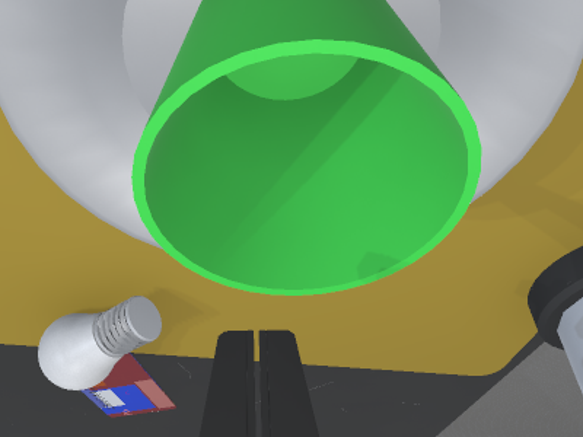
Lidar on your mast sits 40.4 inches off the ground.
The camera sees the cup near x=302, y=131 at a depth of 8.4 inches.
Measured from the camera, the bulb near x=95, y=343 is 11.6 inches away.
